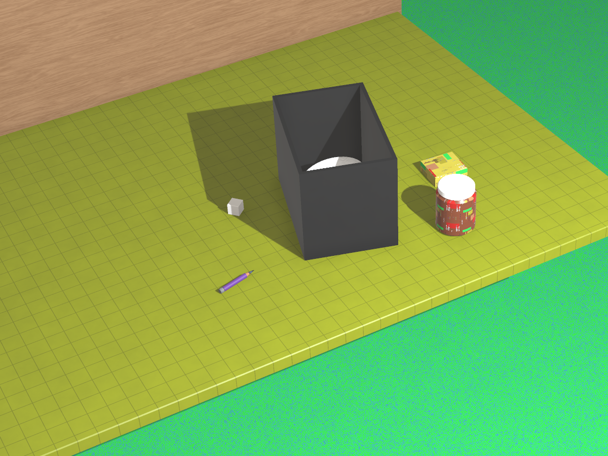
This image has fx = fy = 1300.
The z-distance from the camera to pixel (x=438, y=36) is 493 cm.
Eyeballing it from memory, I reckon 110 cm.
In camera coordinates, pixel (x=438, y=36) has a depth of 493 cm.
